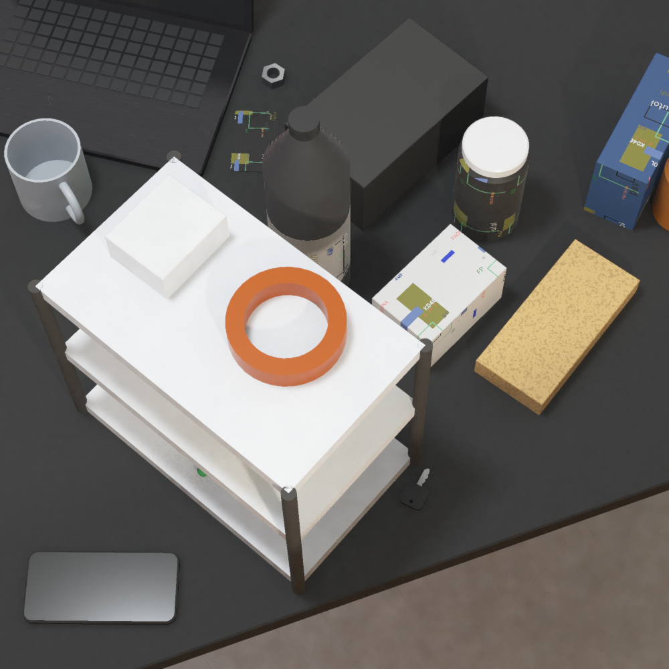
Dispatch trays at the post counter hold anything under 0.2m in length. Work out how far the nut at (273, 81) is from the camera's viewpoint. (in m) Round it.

It's roughly 1.8m from the lens.

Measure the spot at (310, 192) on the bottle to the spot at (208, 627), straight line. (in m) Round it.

Roughly 0.5m in a straight line.

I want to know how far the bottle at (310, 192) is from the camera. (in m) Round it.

Depth: 1.5m.

